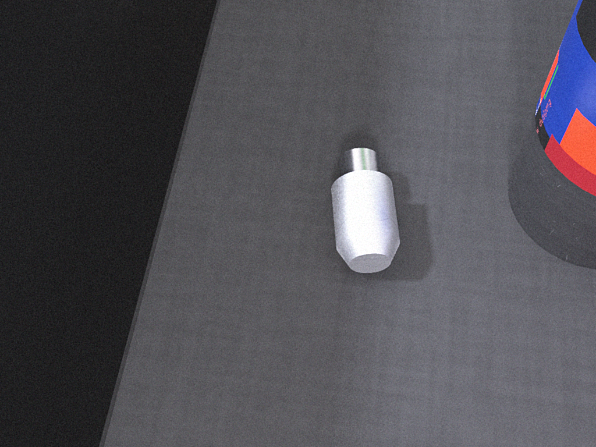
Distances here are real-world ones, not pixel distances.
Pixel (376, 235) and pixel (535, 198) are 5.6 cm apart.
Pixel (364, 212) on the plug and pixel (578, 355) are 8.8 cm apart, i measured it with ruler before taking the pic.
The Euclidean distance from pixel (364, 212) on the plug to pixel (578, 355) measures 8.8 cm.
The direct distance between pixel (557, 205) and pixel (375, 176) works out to 6.3 cm.
